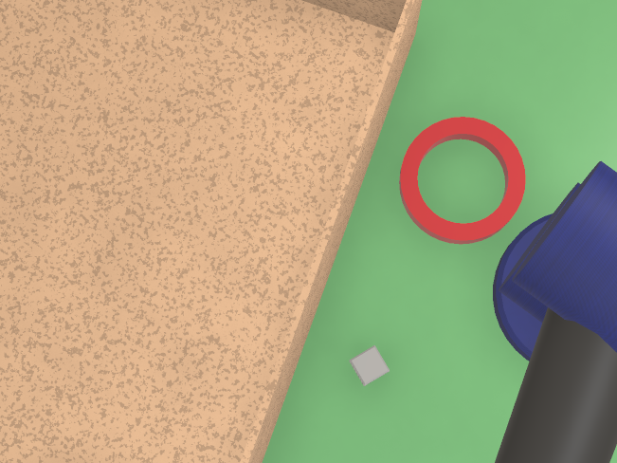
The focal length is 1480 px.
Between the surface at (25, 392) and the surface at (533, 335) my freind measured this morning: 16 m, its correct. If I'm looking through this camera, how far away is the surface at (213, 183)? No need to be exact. About 1.3 m
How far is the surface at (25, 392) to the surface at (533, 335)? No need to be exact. That 16 m doesn't fit this picture. I'd estimate 0.4 m.
